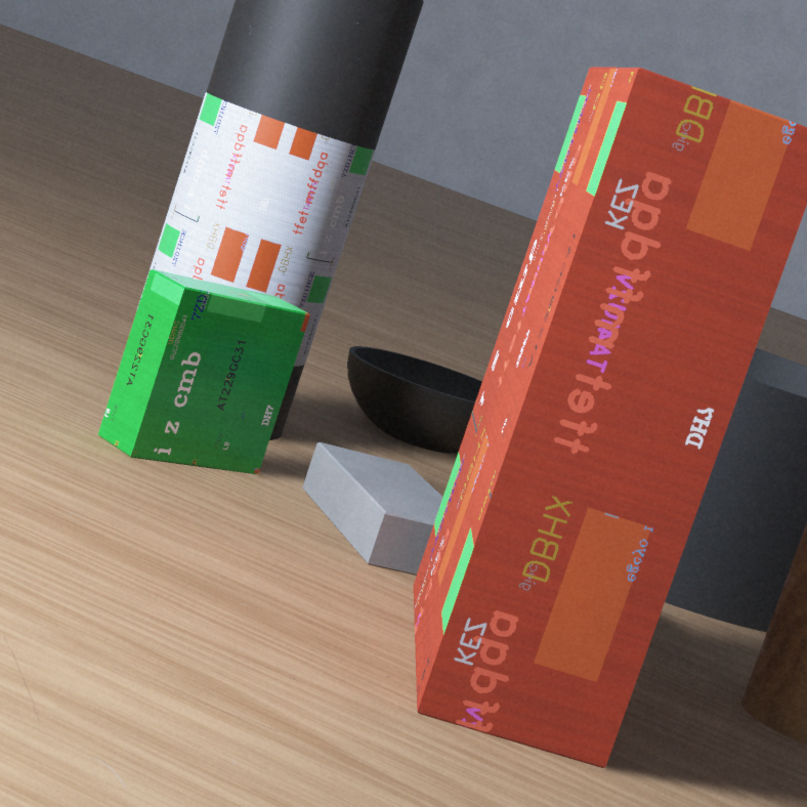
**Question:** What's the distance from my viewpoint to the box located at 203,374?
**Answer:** Roughly 87.4 cm from the viewpoint.

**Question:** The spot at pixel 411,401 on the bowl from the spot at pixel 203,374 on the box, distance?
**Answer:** Looks like 22.5 cm.

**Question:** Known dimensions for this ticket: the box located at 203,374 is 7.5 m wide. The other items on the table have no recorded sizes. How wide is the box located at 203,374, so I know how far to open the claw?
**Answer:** Roughly 7.5 cm. The 7.5 m figure must have the wrong number or unit.

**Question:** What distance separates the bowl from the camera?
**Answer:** Approximately 108.8 cm.

